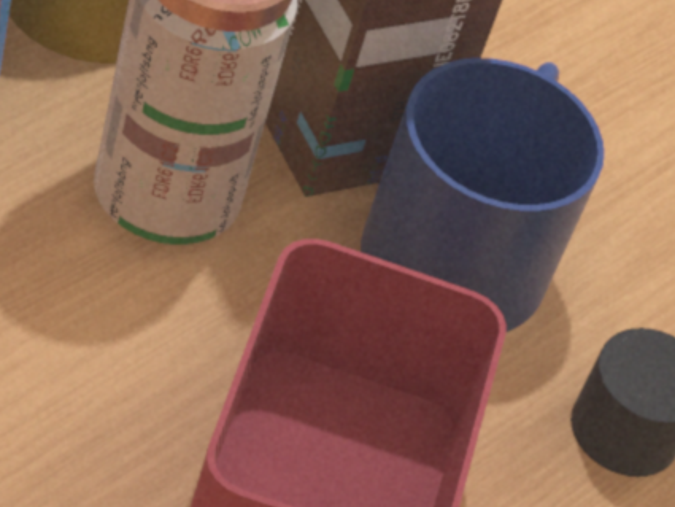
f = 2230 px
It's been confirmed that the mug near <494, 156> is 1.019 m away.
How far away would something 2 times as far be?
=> 2.038 m
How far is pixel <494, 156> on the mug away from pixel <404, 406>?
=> 0.136 m
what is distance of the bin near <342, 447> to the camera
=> 0.93 m
